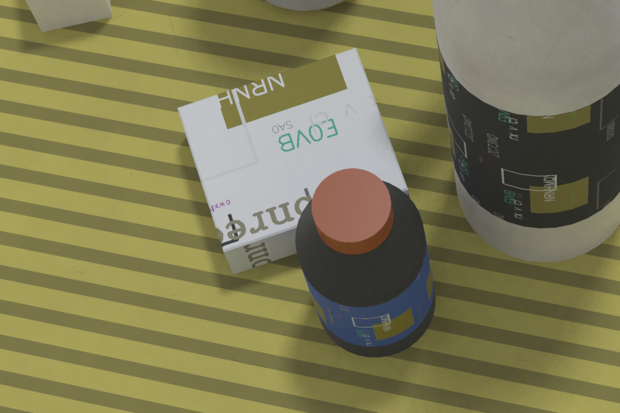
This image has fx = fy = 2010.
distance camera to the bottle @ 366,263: 765 mm.
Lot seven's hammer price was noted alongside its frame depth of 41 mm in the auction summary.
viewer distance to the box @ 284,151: 854 mm.
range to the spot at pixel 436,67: 893 mm.
